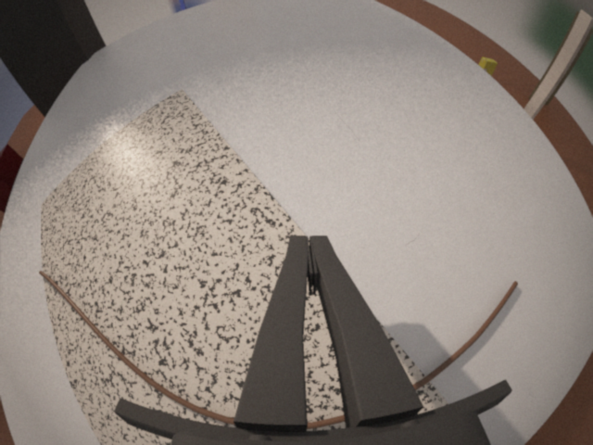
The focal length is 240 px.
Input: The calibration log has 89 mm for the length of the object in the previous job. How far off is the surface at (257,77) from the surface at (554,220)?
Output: roughly 481 mm
